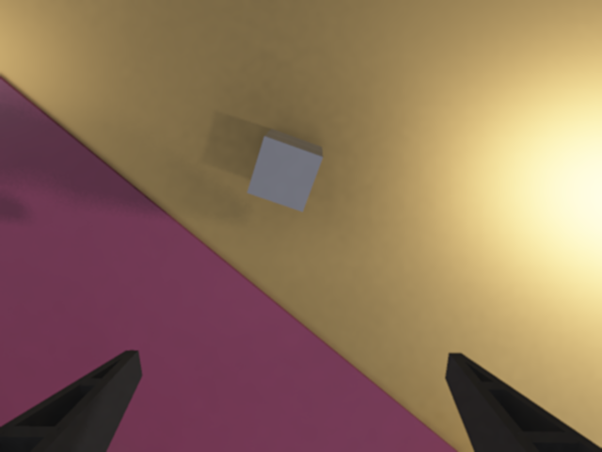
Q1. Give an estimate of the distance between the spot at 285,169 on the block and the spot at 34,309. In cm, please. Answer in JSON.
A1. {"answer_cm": 16.2}

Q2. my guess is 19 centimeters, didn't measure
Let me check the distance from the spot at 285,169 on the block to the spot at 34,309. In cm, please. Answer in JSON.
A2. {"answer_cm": 16.2}

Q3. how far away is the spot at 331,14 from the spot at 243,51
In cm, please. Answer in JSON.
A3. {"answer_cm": 3.8}

